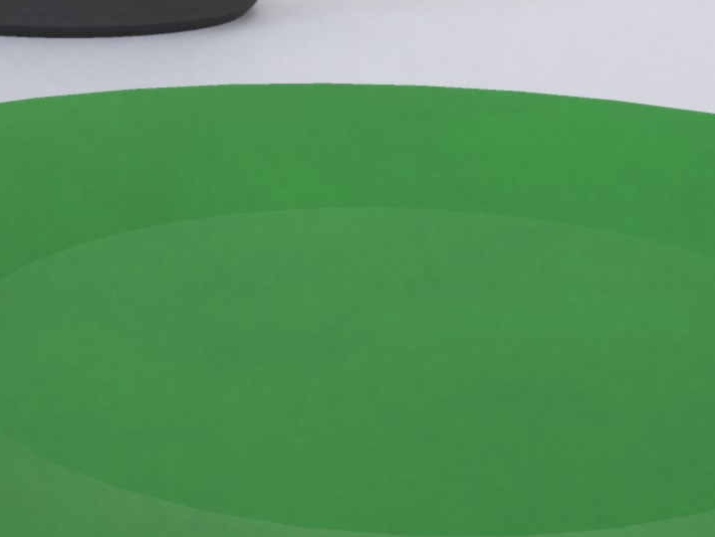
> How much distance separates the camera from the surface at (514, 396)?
approx. 23.3cm
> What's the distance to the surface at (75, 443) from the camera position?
approx. 21.3cm
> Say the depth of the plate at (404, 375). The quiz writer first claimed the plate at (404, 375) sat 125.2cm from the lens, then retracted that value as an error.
approx. 23.9cm
